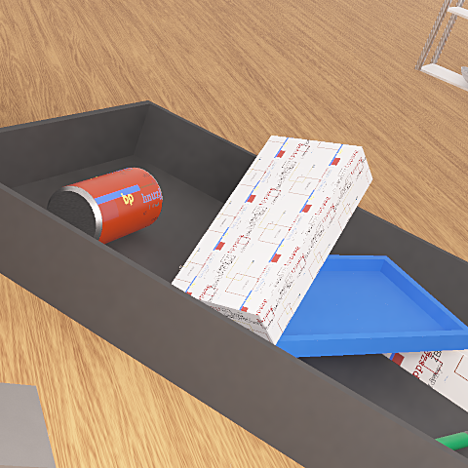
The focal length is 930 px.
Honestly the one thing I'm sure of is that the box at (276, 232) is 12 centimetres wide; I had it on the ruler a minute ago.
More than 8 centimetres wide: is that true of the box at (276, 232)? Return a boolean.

true

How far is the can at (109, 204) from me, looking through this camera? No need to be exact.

105 centimetres

